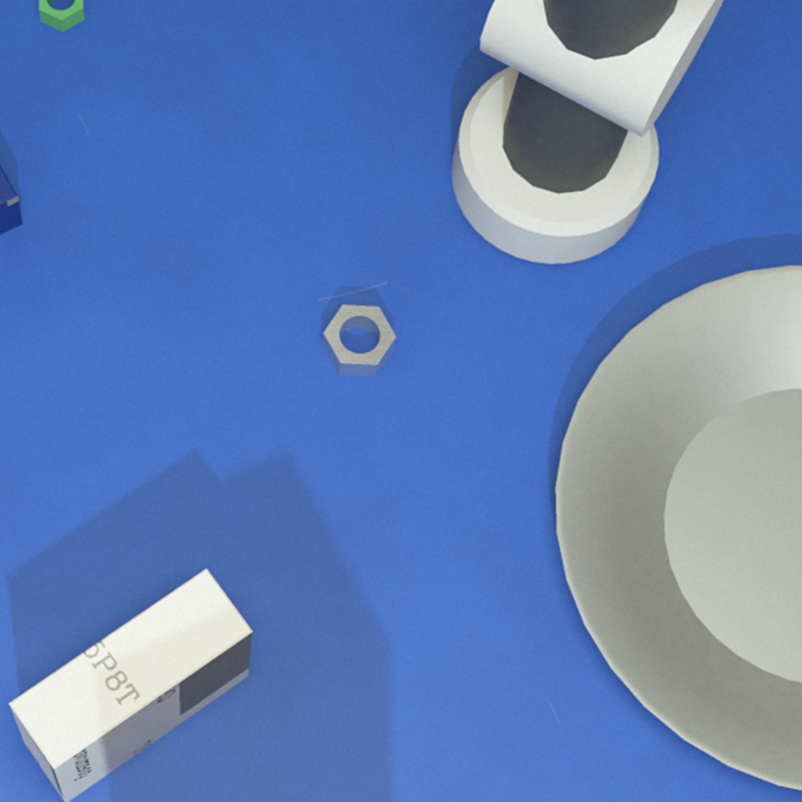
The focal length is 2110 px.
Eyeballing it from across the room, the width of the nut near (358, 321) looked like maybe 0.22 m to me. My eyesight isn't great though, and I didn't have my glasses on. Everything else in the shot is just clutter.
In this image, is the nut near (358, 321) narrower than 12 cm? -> yes
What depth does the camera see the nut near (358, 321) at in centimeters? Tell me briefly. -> 86.7 cm, roughly.
